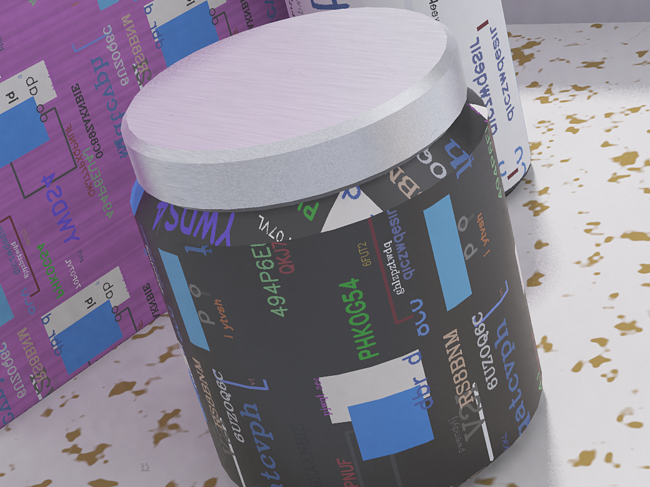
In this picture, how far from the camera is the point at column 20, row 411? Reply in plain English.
The point at column 20, row 411 sits about 41.2 centimetres away.
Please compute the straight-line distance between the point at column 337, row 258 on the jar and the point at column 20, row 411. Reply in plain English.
Straight line: 15.6 centimetres.
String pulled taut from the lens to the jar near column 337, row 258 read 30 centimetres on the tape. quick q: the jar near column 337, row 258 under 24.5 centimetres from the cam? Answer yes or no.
no
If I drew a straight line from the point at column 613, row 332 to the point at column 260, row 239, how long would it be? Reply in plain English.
It comes to 12.7 centimetres.
